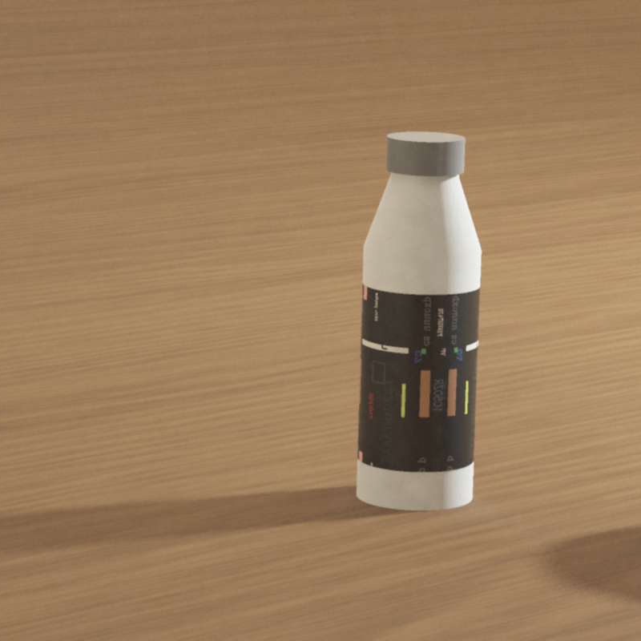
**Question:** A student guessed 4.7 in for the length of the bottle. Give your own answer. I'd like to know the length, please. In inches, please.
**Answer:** 5.7

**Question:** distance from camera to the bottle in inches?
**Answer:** 45.9

